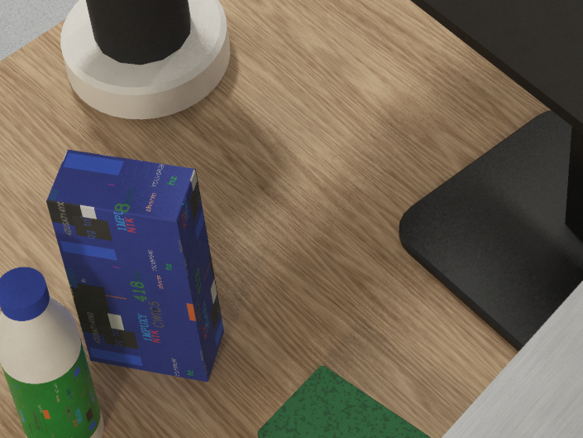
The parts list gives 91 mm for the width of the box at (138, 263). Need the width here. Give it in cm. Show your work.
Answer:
Actual span = 9.1 cm, as given
Answer: 9.1 cm
